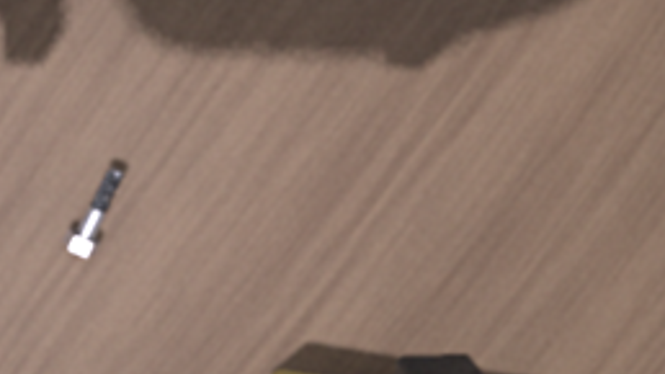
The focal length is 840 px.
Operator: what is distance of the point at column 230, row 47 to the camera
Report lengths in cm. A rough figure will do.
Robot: 21 cm
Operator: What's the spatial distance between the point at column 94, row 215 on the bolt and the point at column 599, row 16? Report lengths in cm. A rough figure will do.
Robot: 15 cm
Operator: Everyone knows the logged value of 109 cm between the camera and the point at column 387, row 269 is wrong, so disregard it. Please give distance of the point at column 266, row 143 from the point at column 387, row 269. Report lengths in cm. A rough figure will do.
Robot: 5 cm
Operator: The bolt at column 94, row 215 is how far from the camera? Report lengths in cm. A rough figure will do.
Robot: 20 cm
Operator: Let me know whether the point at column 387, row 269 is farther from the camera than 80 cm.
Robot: No
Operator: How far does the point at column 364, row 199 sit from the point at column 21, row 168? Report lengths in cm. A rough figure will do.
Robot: 9 cm
